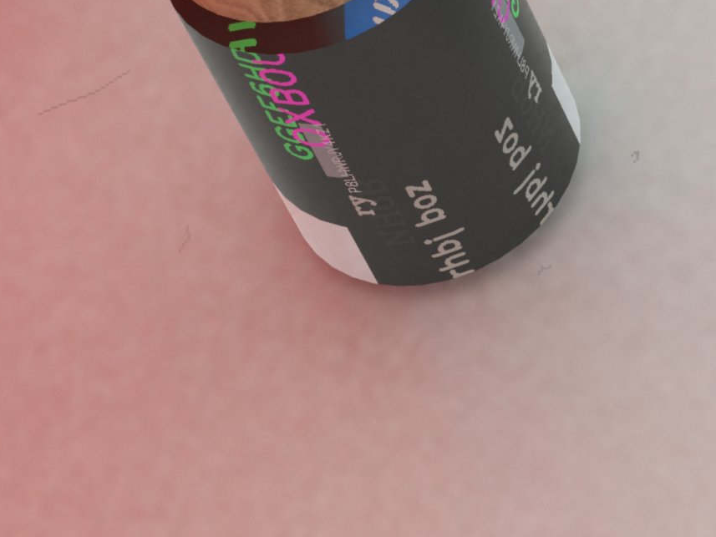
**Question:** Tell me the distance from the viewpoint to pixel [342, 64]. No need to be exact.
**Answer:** Approximately 103 cm

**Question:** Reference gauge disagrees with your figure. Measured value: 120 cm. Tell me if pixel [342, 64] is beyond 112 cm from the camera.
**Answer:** Yes

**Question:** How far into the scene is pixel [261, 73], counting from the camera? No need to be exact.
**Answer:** Approximately 121 cm

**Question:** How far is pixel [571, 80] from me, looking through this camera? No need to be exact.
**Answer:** Approximately 130 cm

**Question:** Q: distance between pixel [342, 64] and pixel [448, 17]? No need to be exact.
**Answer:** Approximately 3 cm

